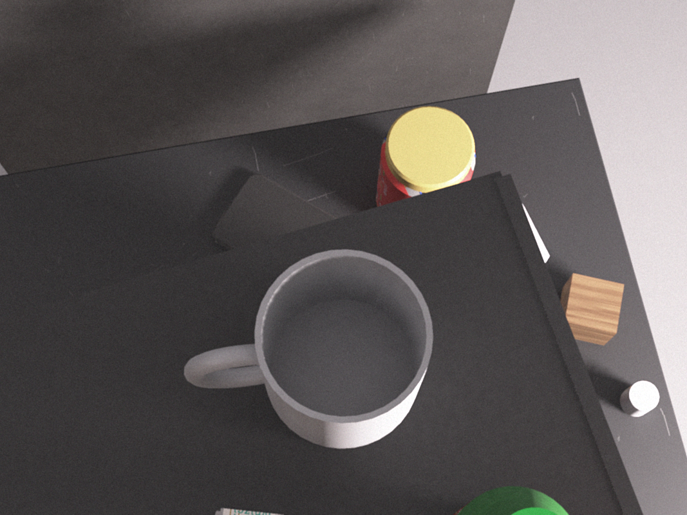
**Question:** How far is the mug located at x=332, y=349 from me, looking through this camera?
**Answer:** Approximately 573 millimetres

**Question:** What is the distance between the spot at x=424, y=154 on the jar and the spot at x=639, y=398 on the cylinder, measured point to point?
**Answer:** Approximately 262 millimetres

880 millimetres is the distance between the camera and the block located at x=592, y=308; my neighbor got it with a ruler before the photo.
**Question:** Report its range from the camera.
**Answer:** 880 millimetres

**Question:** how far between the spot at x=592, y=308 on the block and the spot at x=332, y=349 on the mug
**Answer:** Approximately 371 millimetres

